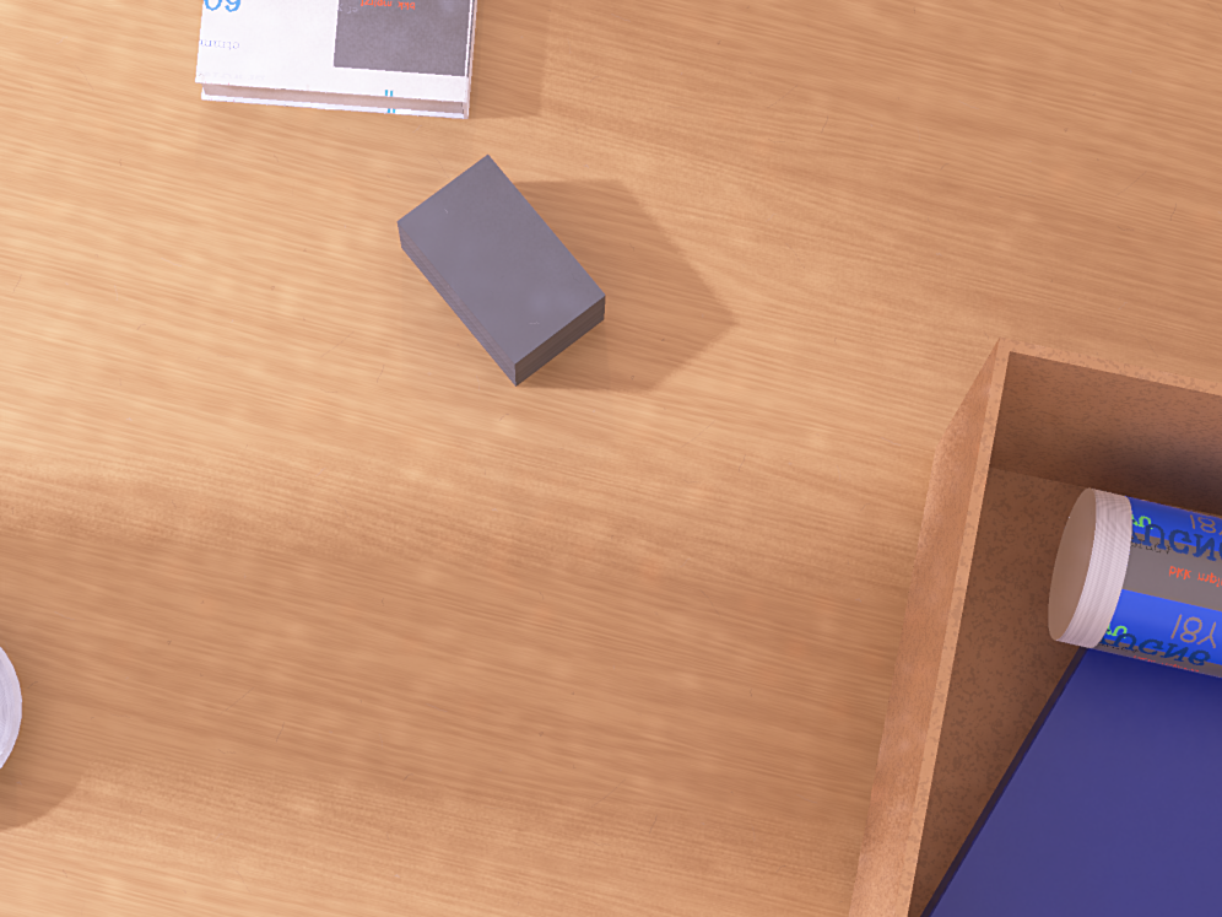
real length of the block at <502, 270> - 87mm
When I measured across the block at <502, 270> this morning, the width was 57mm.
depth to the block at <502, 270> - 1184mm
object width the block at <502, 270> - 57mm
